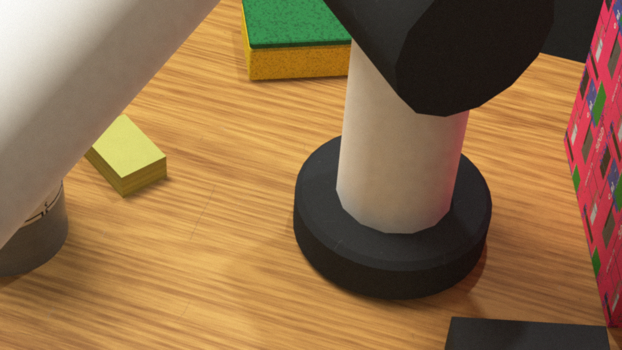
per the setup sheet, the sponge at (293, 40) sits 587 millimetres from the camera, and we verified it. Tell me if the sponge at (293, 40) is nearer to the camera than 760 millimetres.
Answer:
yes
